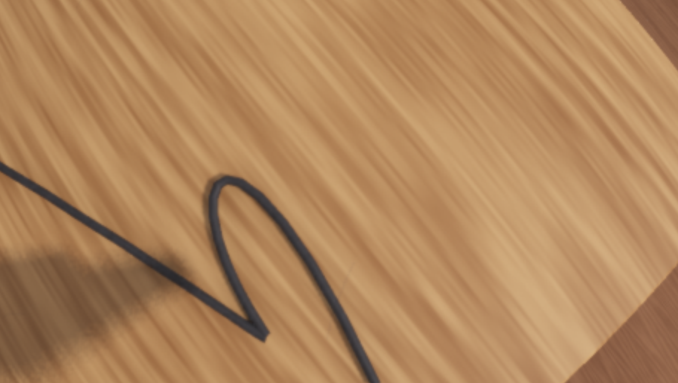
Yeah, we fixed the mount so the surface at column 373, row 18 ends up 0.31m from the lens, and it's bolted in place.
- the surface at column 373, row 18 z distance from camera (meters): 0.31
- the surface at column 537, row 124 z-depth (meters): 0.3
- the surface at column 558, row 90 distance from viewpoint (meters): 0.31
